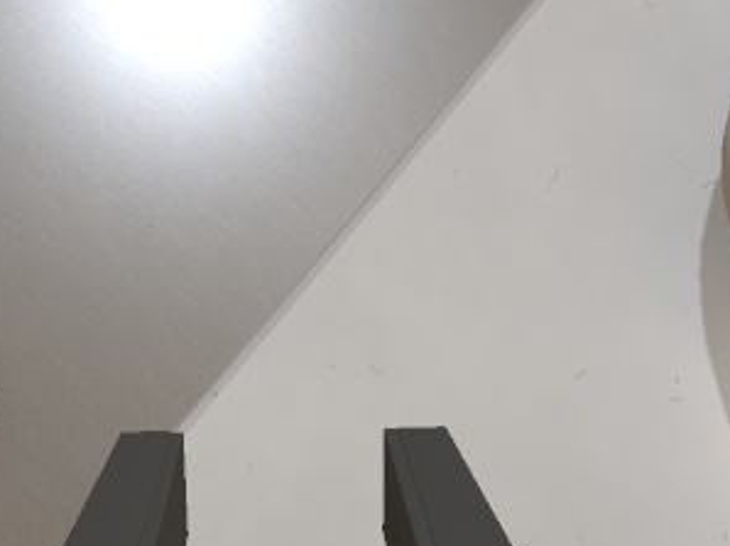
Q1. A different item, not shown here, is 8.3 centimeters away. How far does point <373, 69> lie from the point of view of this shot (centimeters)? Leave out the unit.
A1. 99.1

